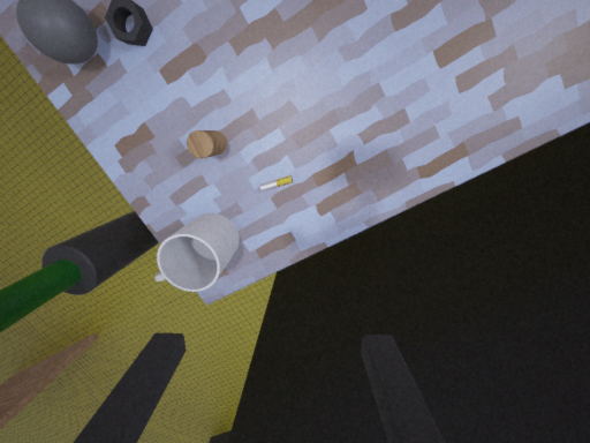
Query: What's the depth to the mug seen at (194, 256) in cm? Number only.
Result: 38.9
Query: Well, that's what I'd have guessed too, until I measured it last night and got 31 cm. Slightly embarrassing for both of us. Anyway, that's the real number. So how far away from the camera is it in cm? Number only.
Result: 31
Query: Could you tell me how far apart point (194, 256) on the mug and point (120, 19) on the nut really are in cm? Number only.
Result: 24.2
